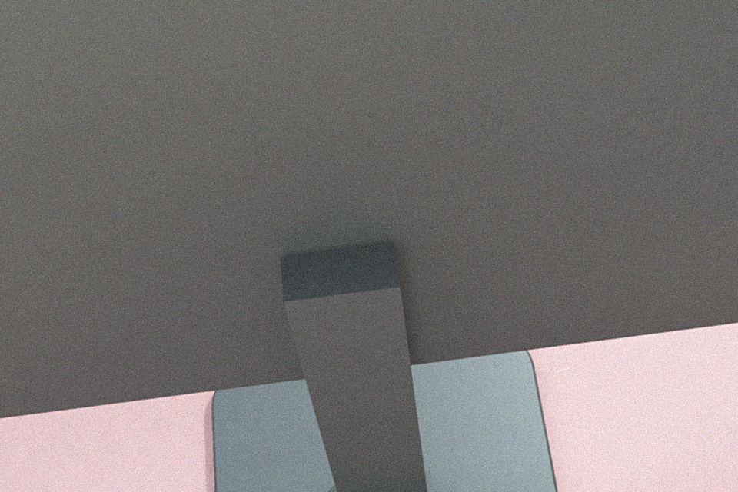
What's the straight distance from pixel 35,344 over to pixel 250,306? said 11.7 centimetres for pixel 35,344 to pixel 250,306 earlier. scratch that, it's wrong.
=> 11.4 centimetres
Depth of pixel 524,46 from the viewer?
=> 52.5 centimetres
